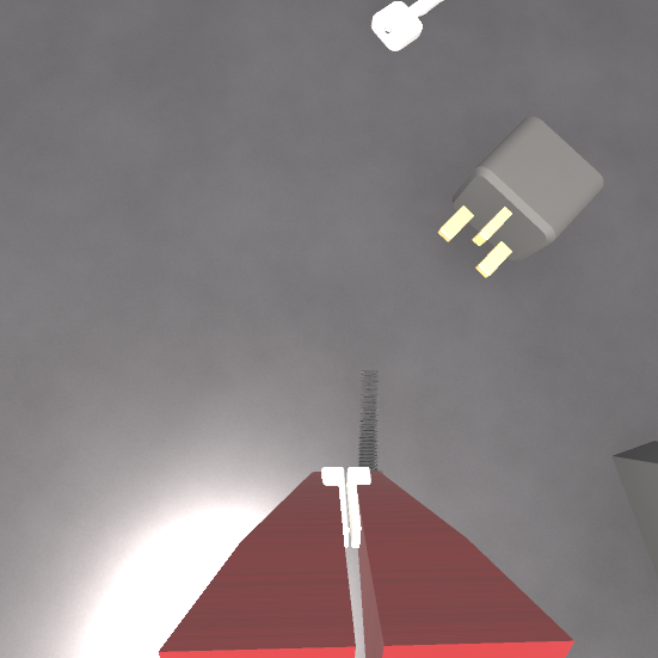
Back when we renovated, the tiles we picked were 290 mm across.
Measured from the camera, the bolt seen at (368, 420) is 181 mm away.
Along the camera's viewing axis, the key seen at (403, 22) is 217 mm out.
